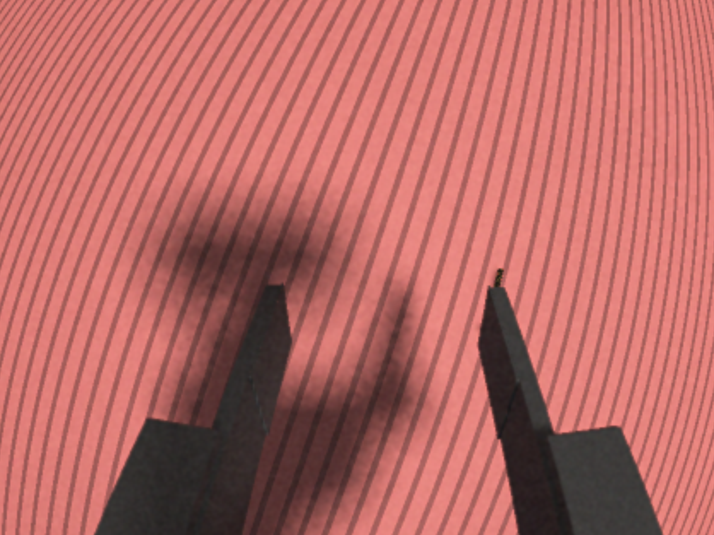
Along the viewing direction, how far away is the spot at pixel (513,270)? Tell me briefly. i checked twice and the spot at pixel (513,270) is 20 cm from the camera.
20 cm.
